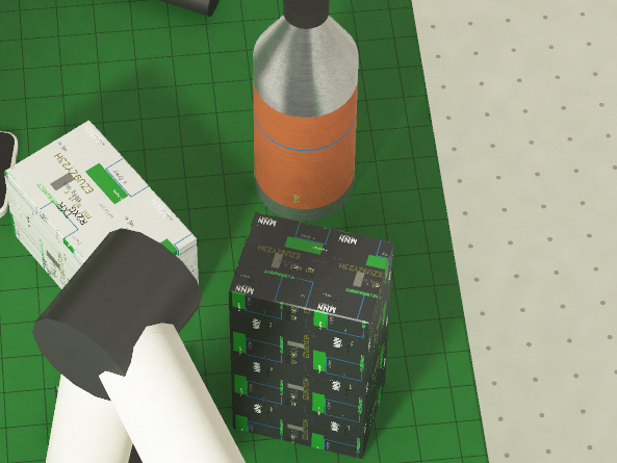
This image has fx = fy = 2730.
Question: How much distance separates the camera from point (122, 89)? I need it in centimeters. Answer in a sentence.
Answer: The distance from the camera to point (122, 89) is 195 centimetres.

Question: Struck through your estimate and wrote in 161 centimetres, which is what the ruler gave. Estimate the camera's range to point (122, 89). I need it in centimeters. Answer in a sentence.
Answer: Point (122, 89) has a depth from the camera of 161 centimetres.

